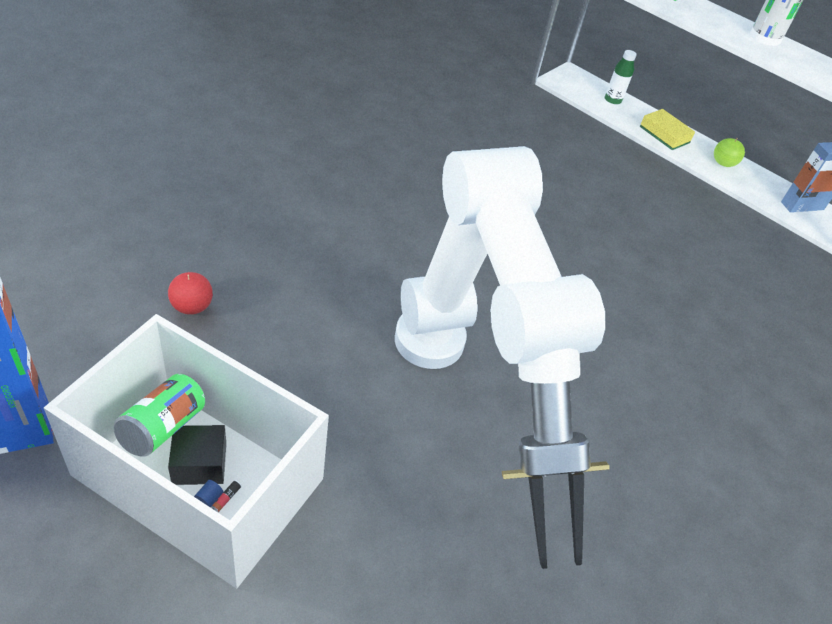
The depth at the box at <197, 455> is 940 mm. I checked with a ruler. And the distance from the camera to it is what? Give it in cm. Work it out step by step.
Distance ≈ 94.0 cm (your figure)
Answer: 94.0 cm
